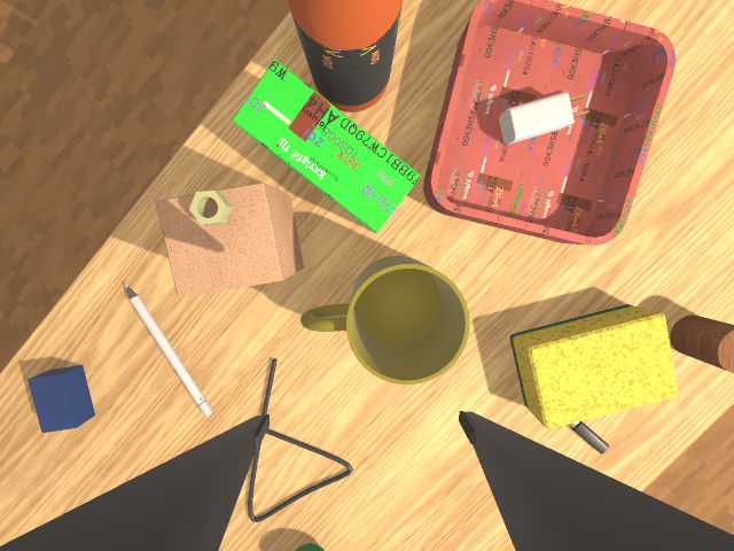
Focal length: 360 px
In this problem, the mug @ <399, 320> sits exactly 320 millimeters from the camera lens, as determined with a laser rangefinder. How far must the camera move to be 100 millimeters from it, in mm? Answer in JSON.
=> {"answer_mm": 220}
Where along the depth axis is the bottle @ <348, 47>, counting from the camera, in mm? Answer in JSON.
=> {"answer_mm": 196}
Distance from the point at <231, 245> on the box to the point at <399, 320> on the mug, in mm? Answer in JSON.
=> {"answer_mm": 158}
